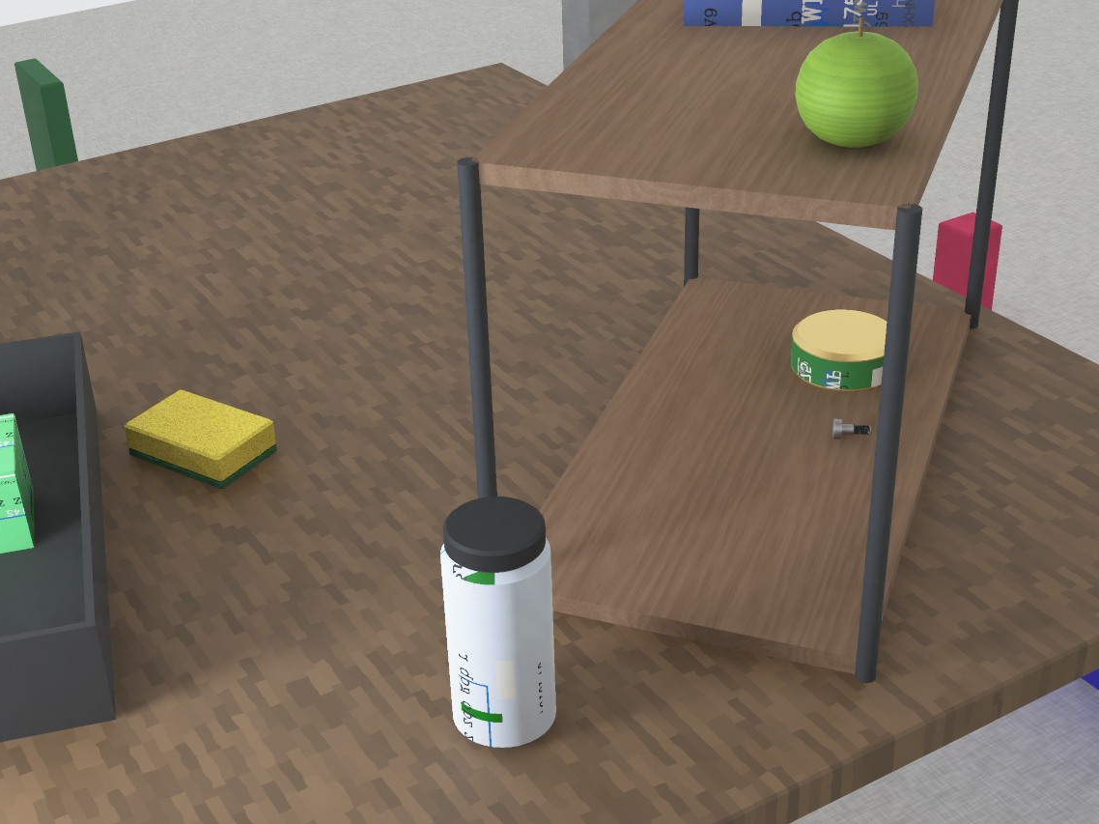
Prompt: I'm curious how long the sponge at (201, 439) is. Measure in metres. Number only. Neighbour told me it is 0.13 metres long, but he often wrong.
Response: 0.11

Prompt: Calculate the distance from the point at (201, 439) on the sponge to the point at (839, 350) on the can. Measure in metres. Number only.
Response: 0.51

